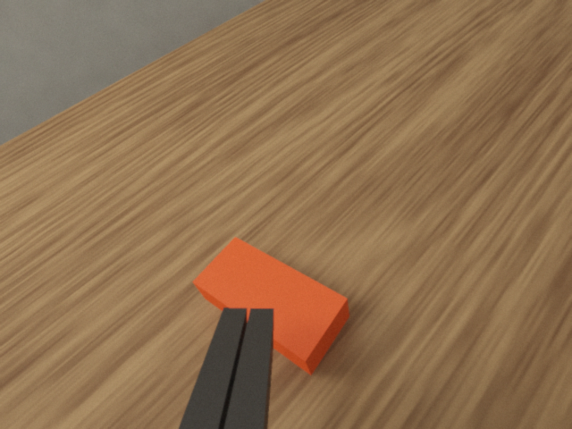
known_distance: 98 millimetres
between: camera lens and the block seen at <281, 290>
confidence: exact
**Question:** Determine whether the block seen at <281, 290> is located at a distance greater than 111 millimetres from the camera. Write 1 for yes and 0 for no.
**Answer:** 0

